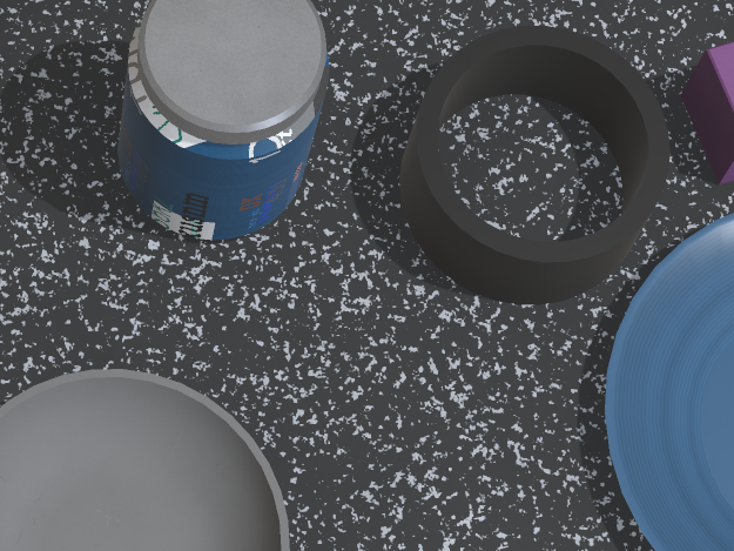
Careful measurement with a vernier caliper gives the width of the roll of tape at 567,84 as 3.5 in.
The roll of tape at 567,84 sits 45.4 in from the camera.
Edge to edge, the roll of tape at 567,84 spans 3.5 in.
